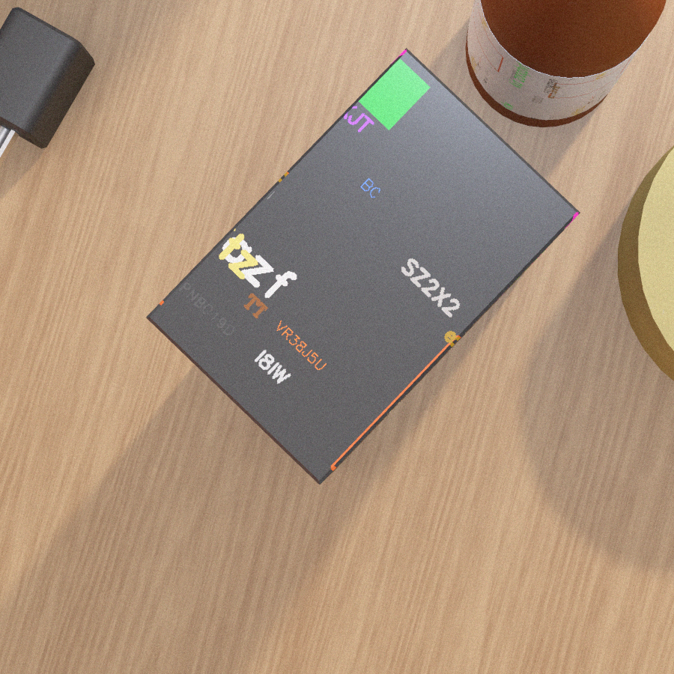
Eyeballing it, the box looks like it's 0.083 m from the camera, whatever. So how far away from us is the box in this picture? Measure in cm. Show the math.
True size ≈ 6.3 cm
Edge pixels: (277, 182), (450, 349)
Size in pixels = √((450 - 277)² + (349 - 182)²) = 240 px
Focal length ≈ 1670 px
Depth = focal length × true size / size in pixels = 1670 × 6.3 / 240 = 43.8 cm
